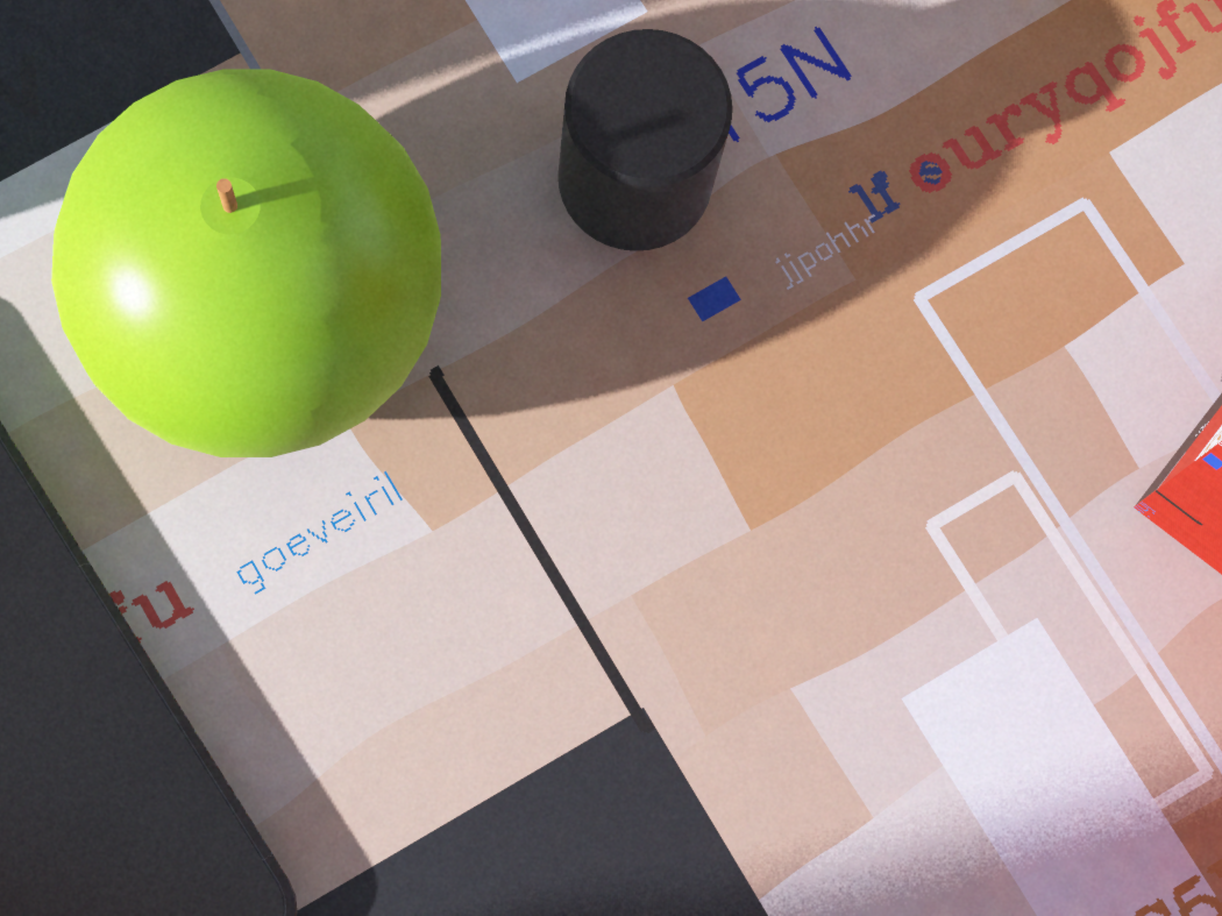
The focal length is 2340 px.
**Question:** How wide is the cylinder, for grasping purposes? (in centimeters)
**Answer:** 2.9cm

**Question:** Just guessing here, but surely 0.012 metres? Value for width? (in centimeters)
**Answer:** 2.9cm

